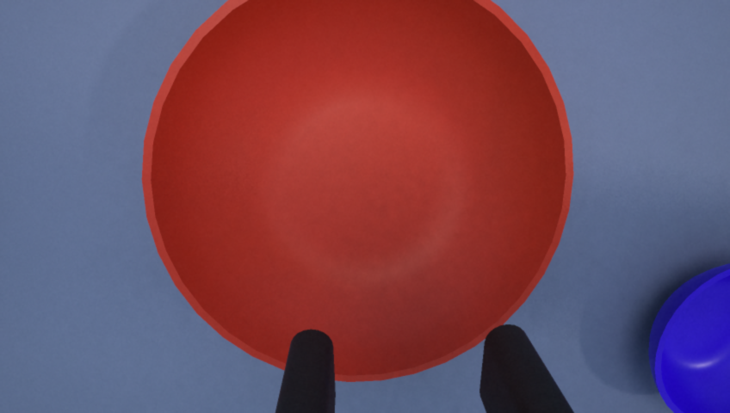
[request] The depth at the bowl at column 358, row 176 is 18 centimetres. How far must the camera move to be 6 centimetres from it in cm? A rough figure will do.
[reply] 12 centimetres
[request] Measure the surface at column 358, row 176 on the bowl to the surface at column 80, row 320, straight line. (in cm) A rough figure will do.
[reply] 14 centimetres
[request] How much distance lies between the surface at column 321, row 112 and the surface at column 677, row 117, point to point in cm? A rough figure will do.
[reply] 16 centimetres
